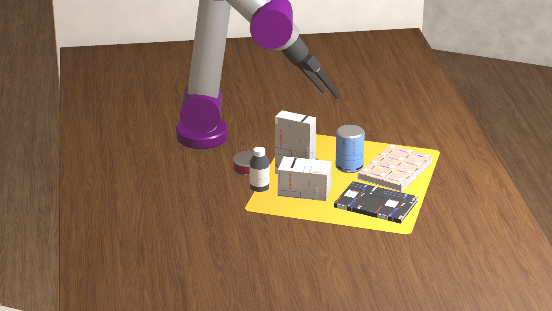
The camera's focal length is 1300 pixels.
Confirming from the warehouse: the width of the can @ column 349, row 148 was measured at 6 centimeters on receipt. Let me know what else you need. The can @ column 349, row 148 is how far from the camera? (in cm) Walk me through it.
True size = 6.0 cm (your figure)
Edge pixels: (335, 148), (363, 149)
Apparent size = √((363 - 335)² + (149 - 148)²) = 28 px
Depth = focal length · true size / apparent size = 1300 · 6.0 / 28 = 278.6 cm
